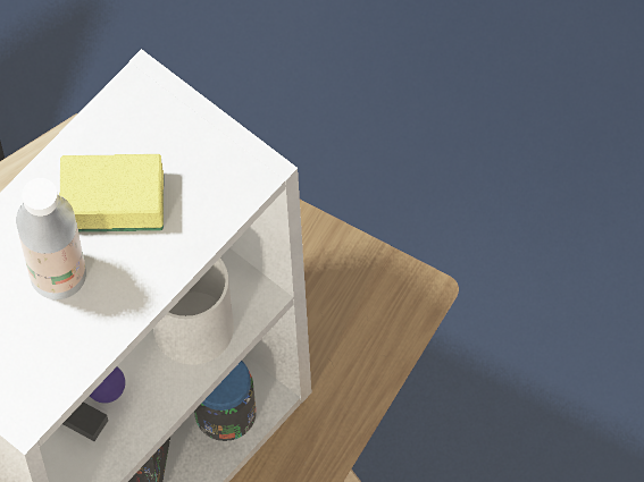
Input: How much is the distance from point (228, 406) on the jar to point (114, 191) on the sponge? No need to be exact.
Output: roughly 0.5 m
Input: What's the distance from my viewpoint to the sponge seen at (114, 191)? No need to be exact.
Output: Approximately 2.9 m.
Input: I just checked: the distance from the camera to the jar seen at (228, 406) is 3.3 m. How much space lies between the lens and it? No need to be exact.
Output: The camera is 3.3 m from the jar seen at (228, 406).
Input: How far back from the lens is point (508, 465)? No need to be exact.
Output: The camera is 4.2 m from point (508, 465).
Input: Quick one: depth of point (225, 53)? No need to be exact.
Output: It's 4.5 m away.
